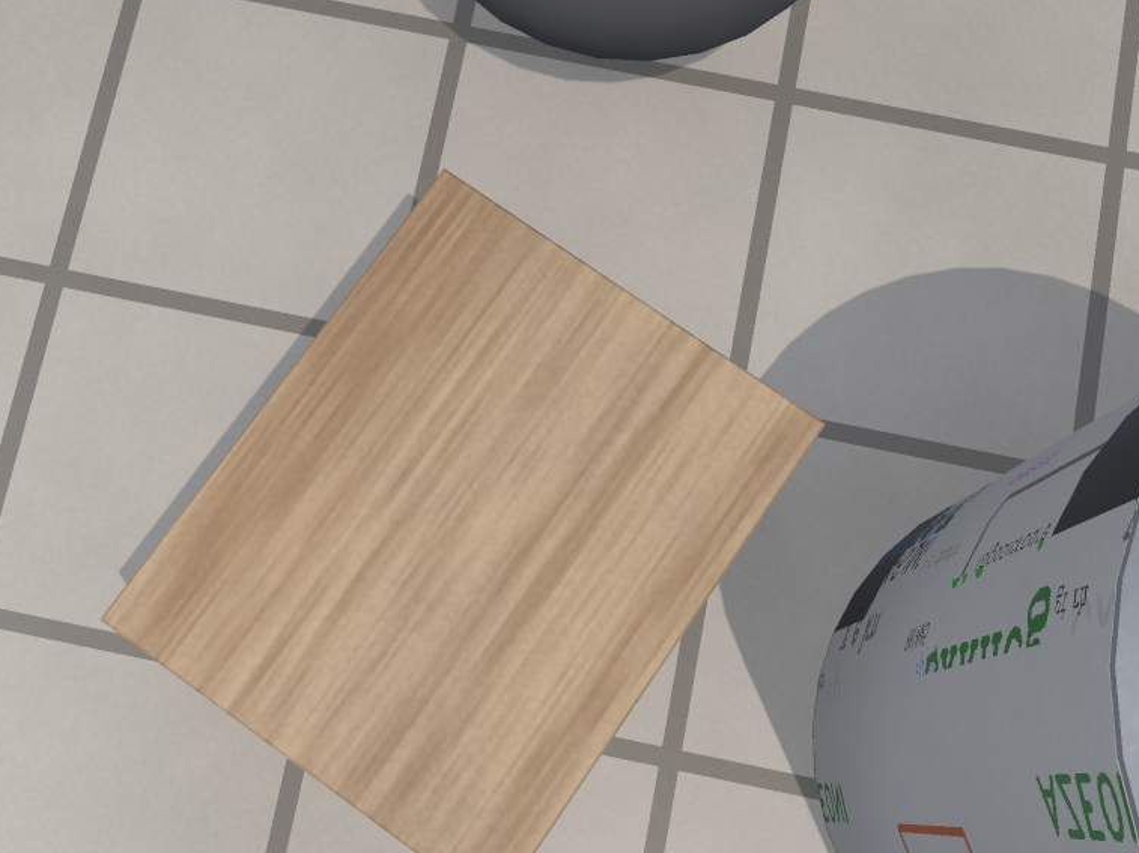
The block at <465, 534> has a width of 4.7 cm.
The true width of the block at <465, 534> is 4.7 cm.
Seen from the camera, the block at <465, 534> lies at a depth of 15.9 cm.
